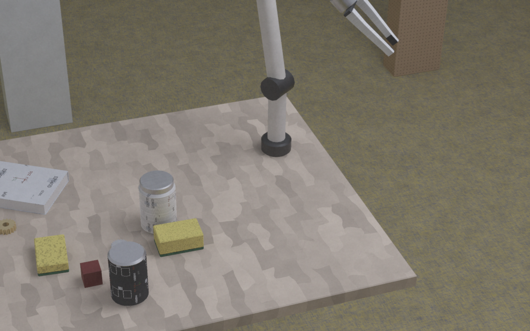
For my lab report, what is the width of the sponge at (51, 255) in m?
0.06 m
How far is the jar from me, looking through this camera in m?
2.12 m
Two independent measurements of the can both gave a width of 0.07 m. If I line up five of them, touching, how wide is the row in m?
0.35 m
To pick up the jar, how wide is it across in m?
0.07 m
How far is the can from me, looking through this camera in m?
1.89 m
